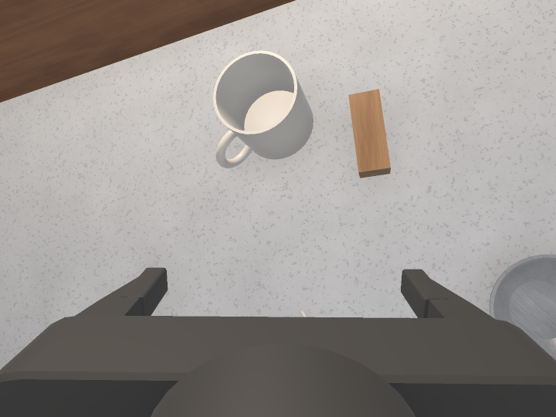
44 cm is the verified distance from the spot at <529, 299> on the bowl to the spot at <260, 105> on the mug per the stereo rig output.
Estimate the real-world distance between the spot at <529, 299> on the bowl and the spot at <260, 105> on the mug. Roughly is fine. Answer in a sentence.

Taking depth into account, the spot at <529, 299> on the bowl and the spot at <260, 105> on the mug are 44 cm apart.

